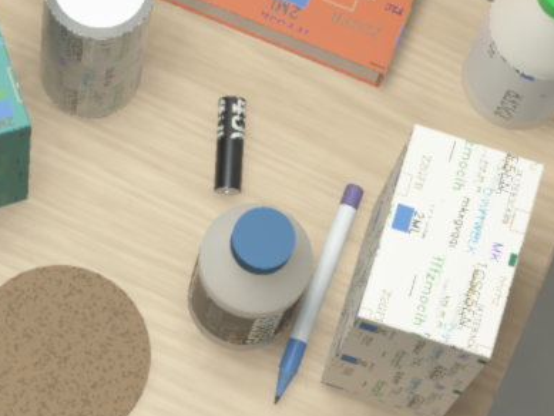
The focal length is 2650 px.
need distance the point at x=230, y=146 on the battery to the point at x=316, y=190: Approximately 0.05 m
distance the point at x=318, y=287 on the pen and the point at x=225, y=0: Approximately 0.16 m
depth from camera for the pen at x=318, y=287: Approximately 1.36 m
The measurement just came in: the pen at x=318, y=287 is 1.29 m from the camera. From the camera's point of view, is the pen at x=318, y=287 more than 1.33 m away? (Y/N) N
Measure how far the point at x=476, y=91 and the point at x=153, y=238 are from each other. Approximately 0.18 m
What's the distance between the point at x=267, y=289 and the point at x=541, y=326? Approximately 1.03 m
